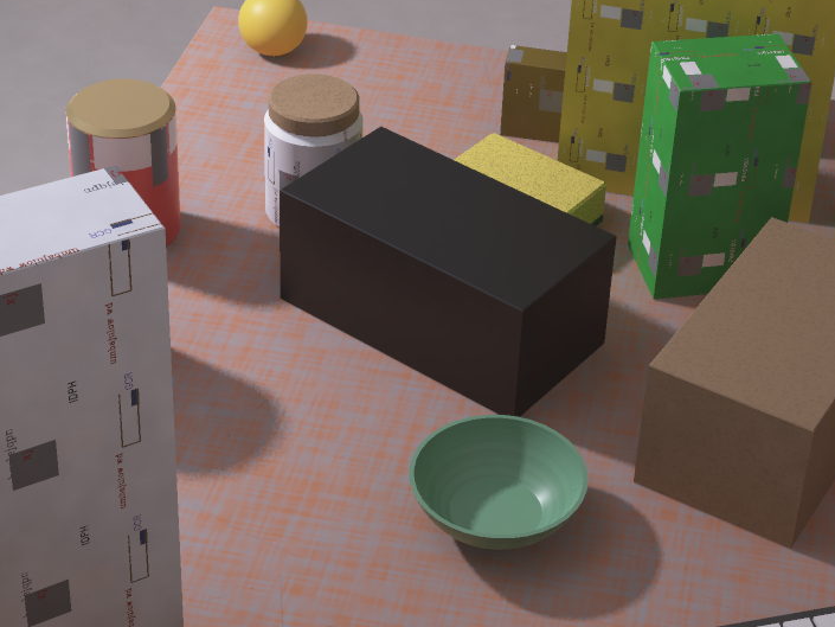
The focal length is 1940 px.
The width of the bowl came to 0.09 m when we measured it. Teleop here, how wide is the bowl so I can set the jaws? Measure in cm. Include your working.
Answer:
True span = 9.0 cm (as stated)
Answer: 9.0 cm
